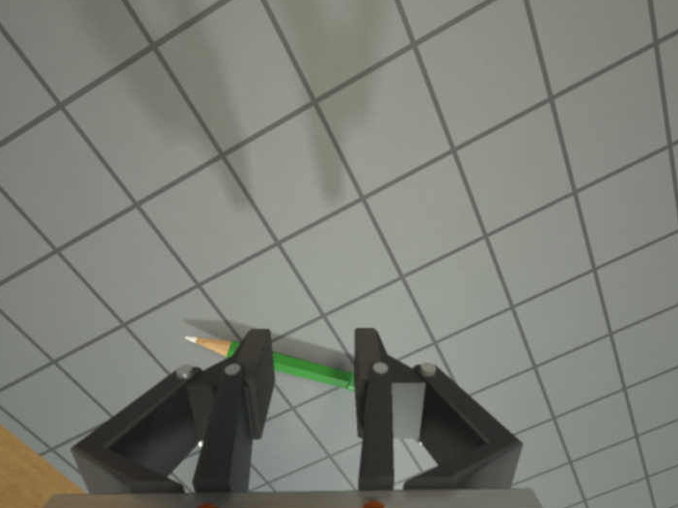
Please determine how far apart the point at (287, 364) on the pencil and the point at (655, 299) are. Approximately 20.9 cm
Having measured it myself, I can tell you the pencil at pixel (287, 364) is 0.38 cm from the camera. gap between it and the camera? About 17.4 cm, going by the photo. Is 0.38 cm a typo?
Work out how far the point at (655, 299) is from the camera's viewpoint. Approximately 18.2 cm
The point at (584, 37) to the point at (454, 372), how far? Approximately 17.5 cm
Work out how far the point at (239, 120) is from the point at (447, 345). Approximately 15.9 cm
